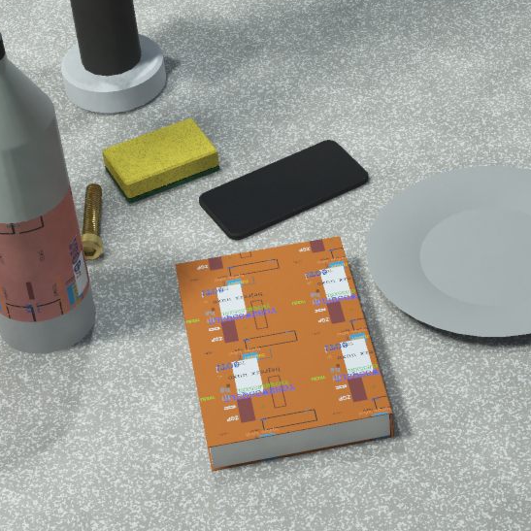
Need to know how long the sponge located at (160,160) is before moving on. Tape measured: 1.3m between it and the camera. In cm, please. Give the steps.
Distance from the camera = 130.0 cm (as stated)
Edges: (112, 178), (209, 142)
Apparent size = sqrt((209 - 112)^2 + (178 - 142)^2) = 103 px
Focal length: about 1680 px
Actual size = distance from the camera * apparent size / focal length = 130.0 * 103 / 1680 = 8.0 cm
